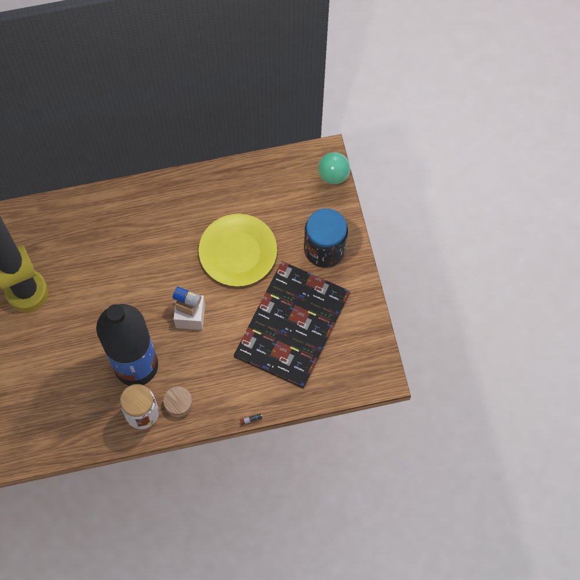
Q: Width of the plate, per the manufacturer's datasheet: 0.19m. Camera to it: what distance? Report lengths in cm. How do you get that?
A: Actual size ≈ 19.0 cm, as given
Opposite edges: (211, 224), (264, 276)
Size in the image = √((264 - 211)² + (276 - 224)²) = 74 px
Focal length ≈ 1190 px
Depth = focal length · actual size / size in the image = 1190 · 19.0 / 74 = 305.5 cm
